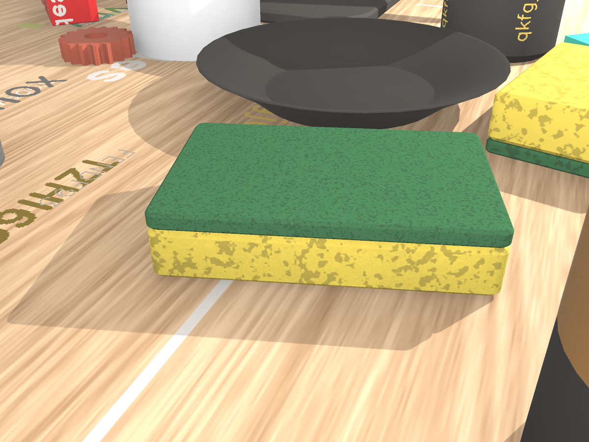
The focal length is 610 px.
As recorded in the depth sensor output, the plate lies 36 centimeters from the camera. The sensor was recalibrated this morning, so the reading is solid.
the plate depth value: 36 centimeters
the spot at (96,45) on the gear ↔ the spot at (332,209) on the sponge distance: 26 centimeters
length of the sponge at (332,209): 11 centimeters
